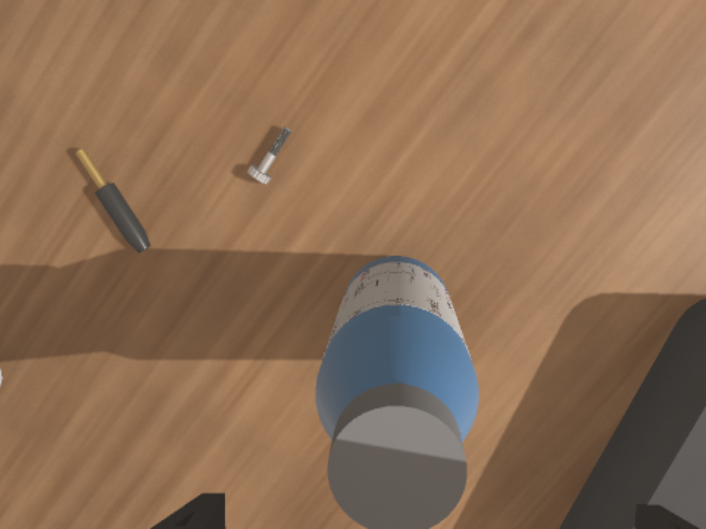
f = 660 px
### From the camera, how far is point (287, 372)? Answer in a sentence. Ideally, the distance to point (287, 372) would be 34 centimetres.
The distance from the camera to point (287, 372) is 28.7 centimetres.

